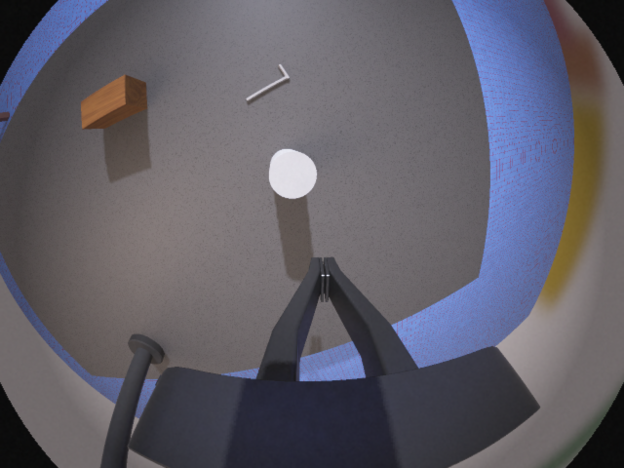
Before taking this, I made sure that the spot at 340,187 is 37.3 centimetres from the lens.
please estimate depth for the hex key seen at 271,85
roughly 27.7 centimetres
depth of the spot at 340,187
37.3 centimetres
